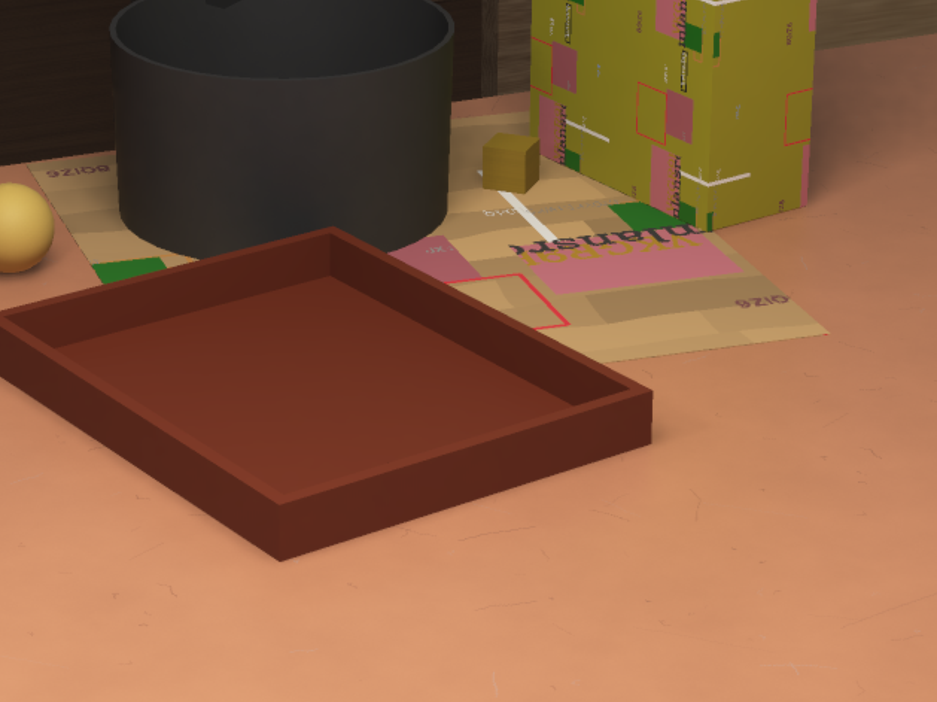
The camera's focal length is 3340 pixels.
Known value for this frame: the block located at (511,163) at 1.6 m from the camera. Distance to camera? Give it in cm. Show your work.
Depth ≈ 160.0 cm (from the question)
There's nothing to calculate: the depth is 160.0 cm.
